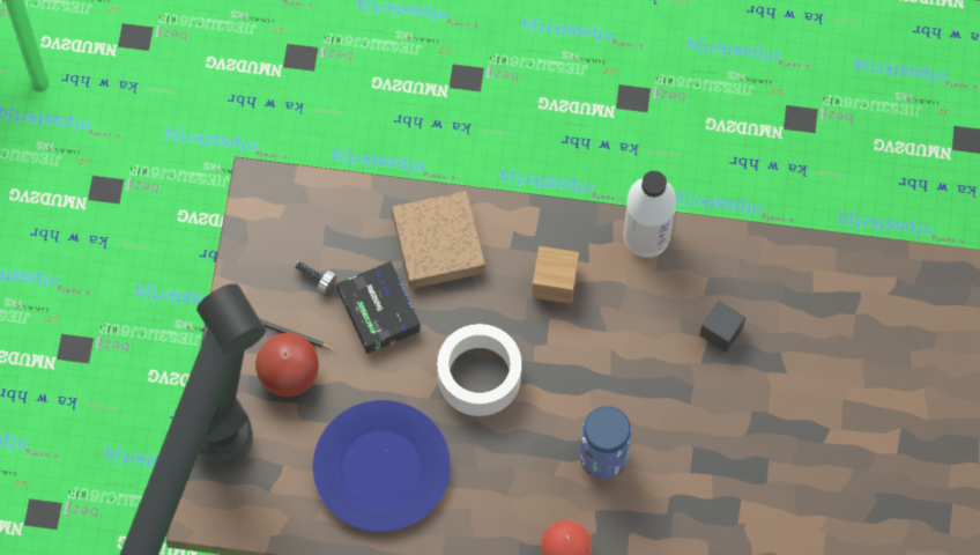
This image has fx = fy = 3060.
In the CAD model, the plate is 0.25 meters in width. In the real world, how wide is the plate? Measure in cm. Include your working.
Real size = 25.0 cm (your figure)
There's nothing to calculate: the width is 25.0 cm.
